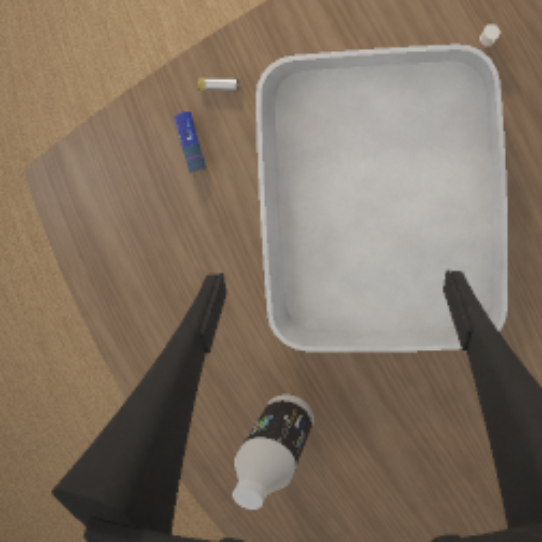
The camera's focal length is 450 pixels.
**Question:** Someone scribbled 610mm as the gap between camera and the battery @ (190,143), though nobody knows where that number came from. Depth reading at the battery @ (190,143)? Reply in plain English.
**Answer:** Close to 500mm.

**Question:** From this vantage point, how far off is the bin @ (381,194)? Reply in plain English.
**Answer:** Estimated at 467mm.

